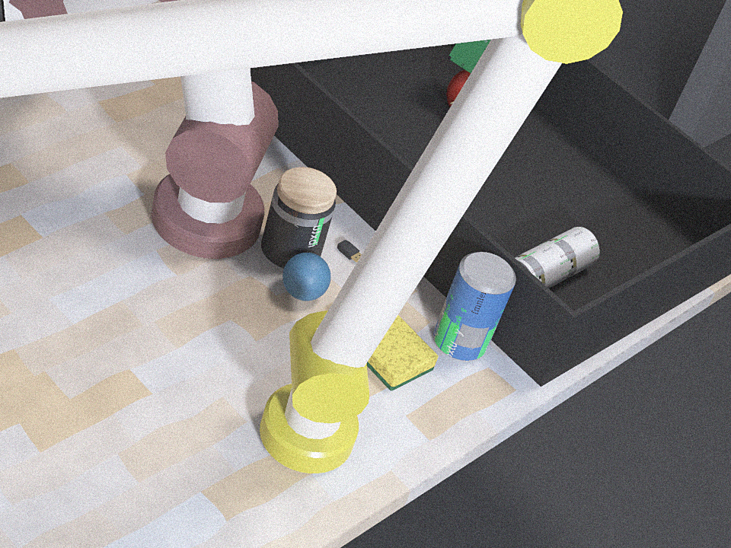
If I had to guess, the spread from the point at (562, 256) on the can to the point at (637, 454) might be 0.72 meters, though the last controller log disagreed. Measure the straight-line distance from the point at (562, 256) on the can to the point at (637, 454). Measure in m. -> 0.85 meters
